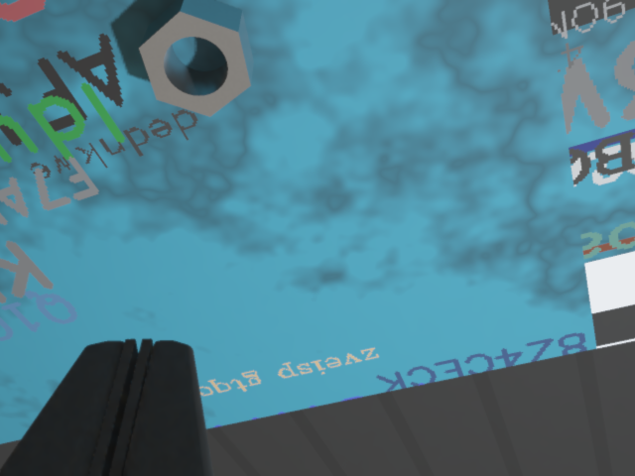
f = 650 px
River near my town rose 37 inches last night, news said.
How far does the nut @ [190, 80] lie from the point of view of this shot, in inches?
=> 7 inches
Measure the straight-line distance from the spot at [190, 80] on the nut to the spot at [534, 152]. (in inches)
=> 4 inches
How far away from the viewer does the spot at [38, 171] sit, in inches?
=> 8 inches
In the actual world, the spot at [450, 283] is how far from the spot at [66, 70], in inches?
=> 6 inches
